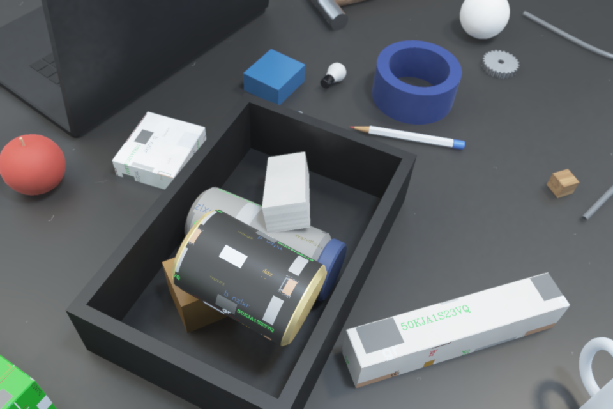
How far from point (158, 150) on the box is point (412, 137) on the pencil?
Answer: roughly 29.7 centimetres
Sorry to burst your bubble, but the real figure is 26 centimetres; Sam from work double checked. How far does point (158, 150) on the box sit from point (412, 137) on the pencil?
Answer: I get 26 centimetres.
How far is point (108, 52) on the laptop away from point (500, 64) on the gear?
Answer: Straight line: 44 centimetres.
